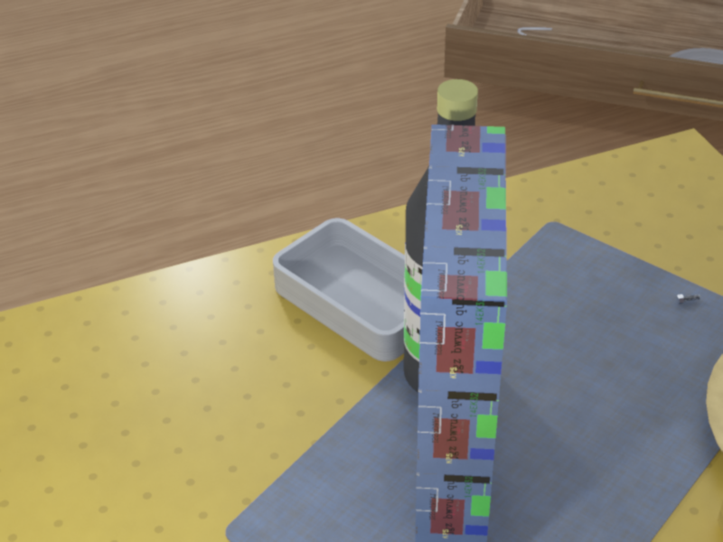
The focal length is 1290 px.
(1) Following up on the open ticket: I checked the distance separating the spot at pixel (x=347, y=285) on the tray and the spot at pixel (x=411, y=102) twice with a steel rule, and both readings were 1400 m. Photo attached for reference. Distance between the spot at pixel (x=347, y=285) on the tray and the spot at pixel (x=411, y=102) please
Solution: It looks closer to 1391 mm, so I'd double-check that 1400 m.
